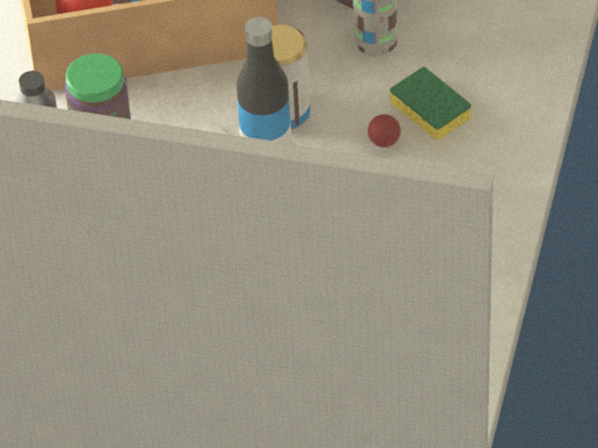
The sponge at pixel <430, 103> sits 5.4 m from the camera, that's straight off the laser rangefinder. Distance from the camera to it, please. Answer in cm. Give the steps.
Distance = 540.0 cm, as given
So the depth is 540.0 cm.
